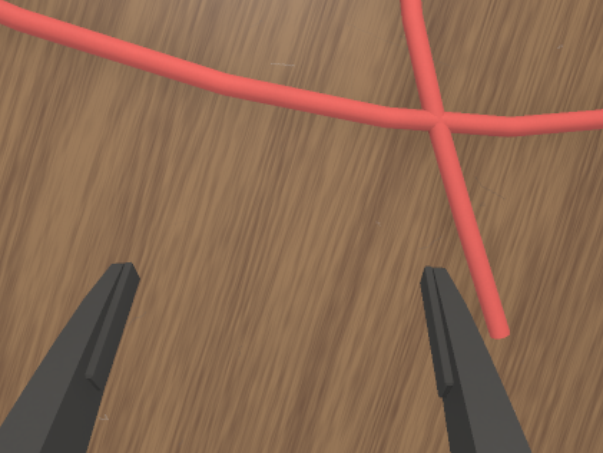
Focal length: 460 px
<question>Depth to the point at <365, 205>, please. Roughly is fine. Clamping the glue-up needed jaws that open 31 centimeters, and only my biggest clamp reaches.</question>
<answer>About 15 centimeters</answer>
